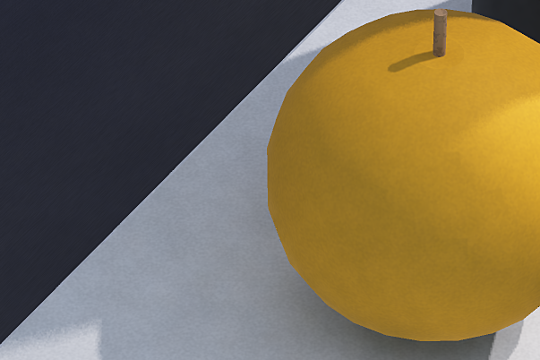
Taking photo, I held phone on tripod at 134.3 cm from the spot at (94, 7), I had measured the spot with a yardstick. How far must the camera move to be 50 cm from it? 84.3 cm
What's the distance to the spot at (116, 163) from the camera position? 124.1 cm
